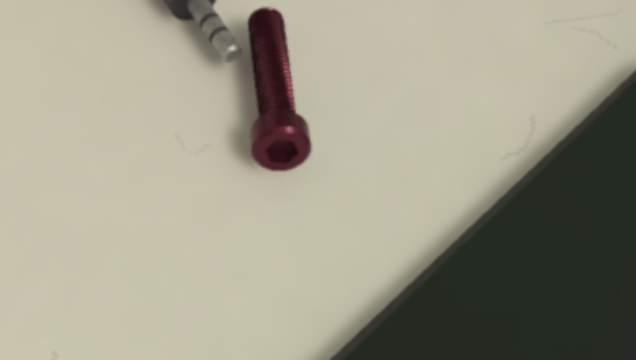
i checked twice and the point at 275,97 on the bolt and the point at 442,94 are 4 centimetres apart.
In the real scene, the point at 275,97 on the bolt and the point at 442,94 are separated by 4 centimetres, point to point.
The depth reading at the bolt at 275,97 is 57 centimetres.
